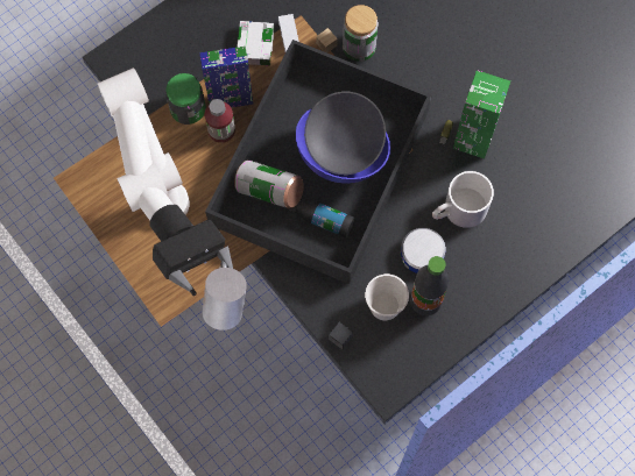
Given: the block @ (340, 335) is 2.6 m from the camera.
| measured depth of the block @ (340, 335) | 2.6 m |
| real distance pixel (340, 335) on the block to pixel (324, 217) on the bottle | 0.27 m |
